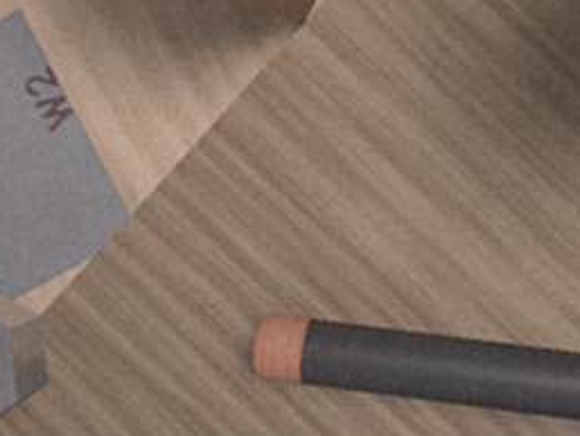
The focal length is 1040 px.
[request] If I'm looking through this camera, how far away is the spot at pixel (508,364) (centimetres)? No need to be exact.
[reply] 24
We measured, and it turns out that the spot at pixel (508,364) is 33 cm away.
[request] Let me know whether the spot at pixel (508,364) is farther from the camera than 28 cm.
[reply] Yep
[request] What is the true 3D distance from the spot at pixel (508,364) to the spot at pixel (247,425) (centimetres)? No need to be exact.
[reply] 10
